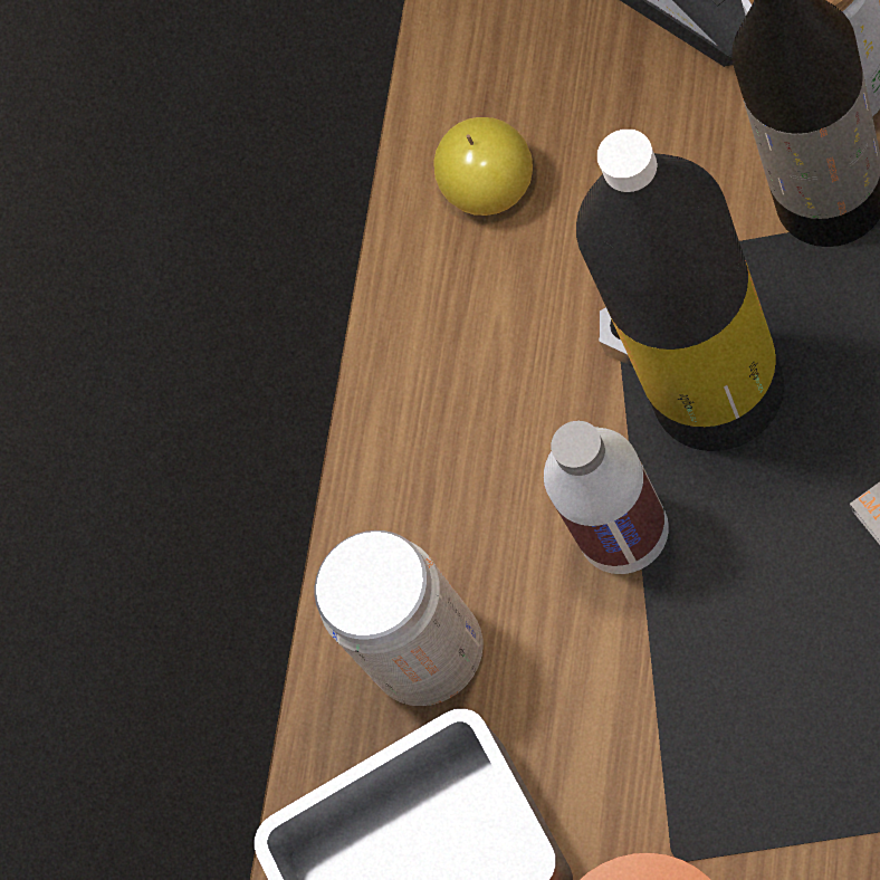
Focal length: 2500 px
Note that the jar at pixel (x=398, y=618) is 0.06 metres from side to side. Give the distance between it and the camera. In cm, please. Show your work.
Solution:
True size = 6.0 cm (from the question)
Edge pixels: (354, 660), (442, 576)
Size in pixels = sqrt((442 - 354)**2 + (660 - 576)**2) = 122 px
Depth = focal length * true size / size in pixels = 2500 * 6.0 / 122 = 123.0 cm
